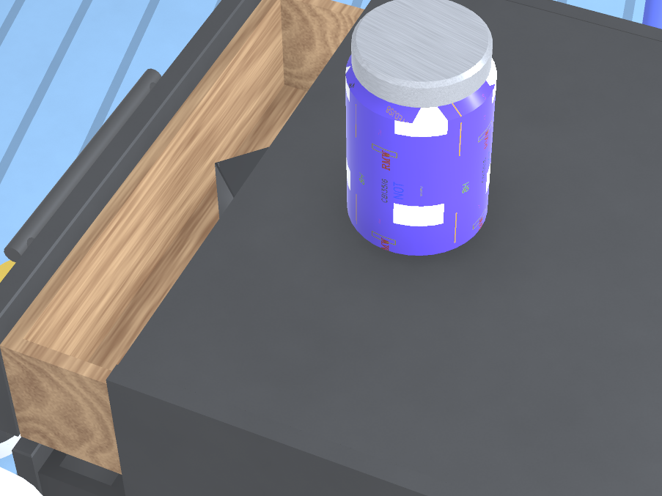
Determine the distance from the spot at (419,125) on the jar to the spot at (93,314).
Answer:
9.1 inches
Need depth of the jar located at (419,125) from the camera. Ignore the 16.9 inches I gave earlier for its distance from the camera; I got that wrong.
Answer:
30.3 inches
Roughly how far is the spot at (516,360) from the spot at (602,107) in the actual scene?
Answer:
7 inches
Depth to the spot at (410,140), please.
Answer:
30.6 inches
